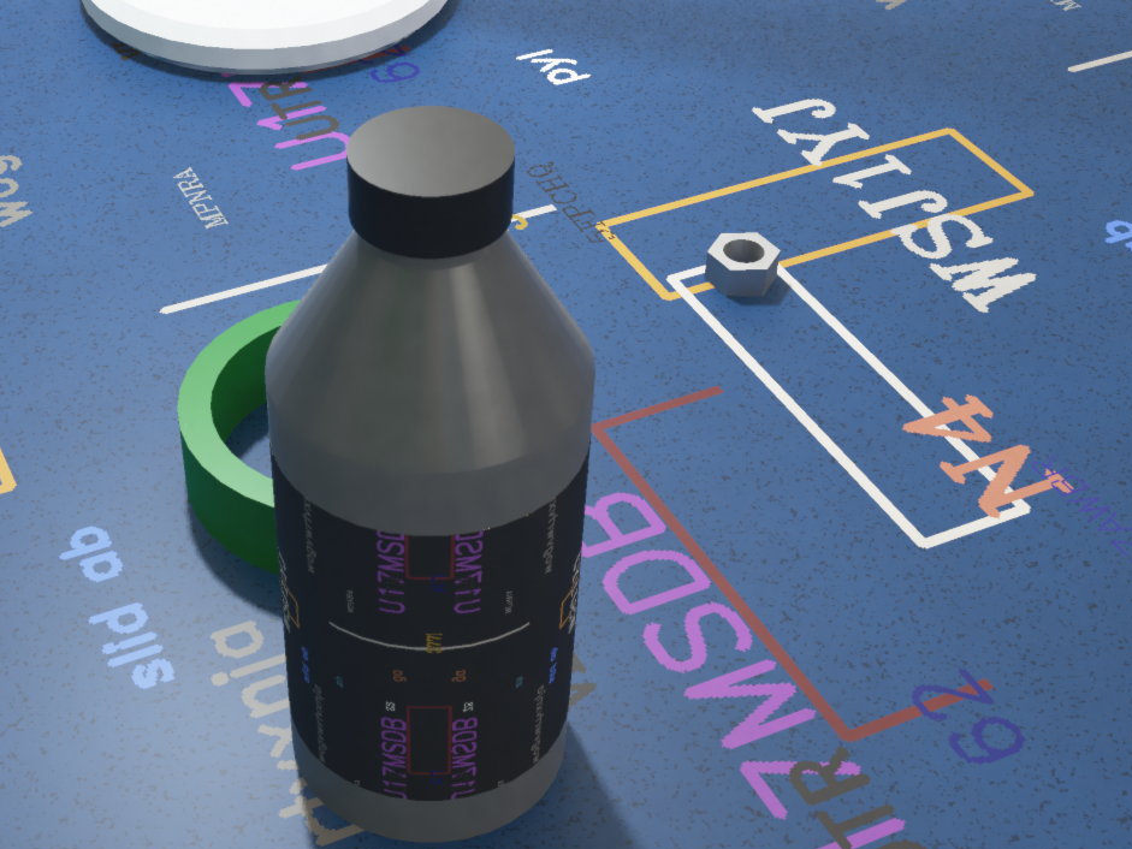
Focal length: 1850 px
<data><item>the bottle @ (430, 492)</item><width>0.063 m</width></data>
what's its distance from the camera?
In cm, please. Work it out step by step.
True span = 6.3 cm (given)
Edges: (272, 473), (587, 473)
Apparent span = 587 − 272 = 315 px
Depth = focal length × true span ÷ apparent span = 1850 × 6.3 ÷ 315 = 37.0 cm
